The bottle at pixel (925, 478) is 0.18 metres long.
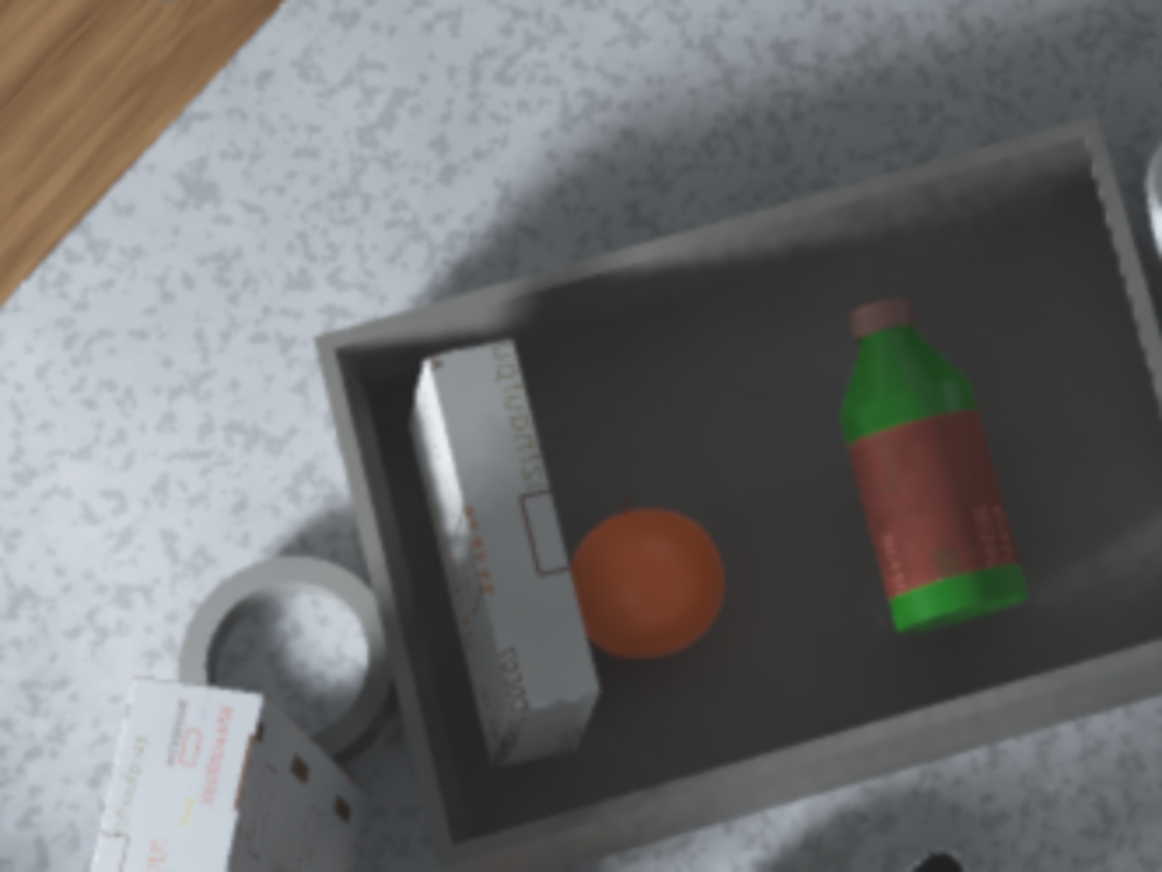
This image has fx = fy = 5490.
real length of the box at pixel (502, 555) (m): 0.23
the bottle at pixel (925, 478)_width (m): 0.07
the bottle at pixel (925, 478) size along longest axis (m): 0.18
